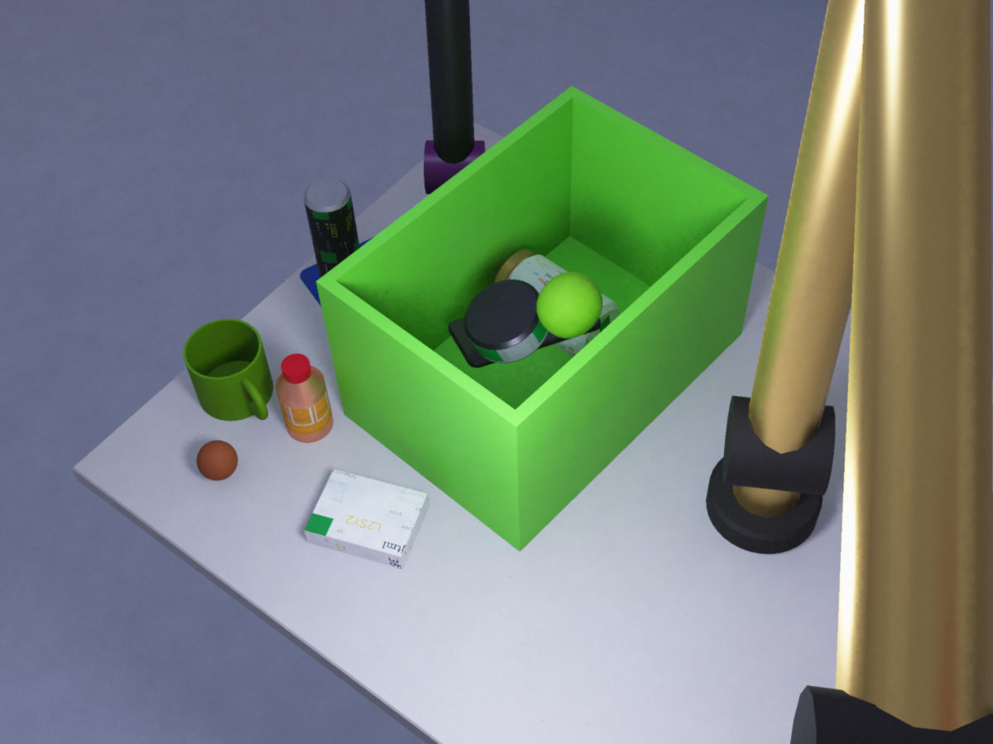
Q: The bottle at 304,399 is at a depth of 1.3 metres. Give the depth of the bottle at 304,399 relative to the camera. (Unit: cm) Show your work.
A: Depth ~ 130.0 cm (from the question)
No estimate is needed, so the answer is 130.0 cm.
